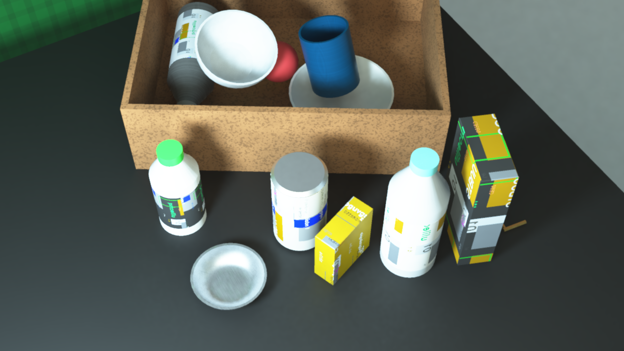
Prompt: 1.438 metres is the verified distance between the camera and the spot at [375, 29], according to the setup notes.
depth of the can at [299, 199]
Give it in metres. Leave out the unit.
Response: 1.072

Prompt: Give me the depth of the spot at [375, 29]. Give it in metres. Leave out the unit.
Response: 1.438

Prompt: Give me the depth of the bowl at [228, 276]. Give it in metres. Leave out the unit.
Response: 1.146

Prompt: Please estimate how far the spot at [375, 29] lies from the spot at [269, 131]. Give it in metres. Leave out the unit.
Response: 0.357

